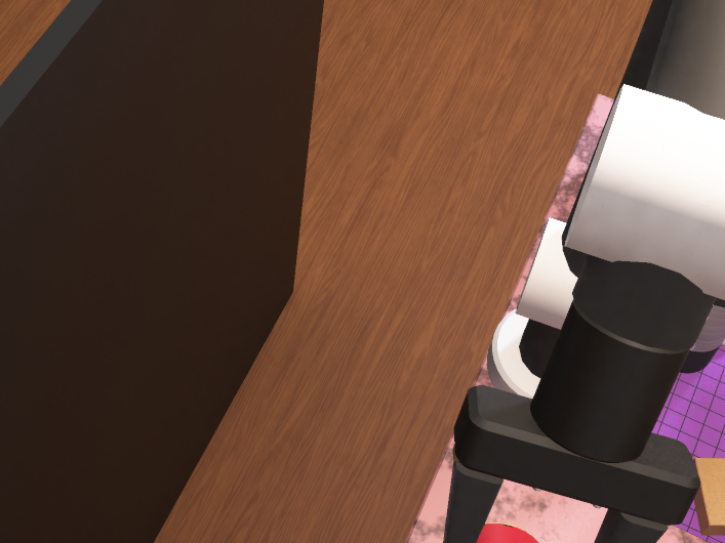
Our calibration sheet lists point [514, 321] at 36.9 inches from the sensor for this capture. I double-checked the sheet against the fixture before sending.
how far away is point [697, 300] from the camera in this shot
19.8 inches
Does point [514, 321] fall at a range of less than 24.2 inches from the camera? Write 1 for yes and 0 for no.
0
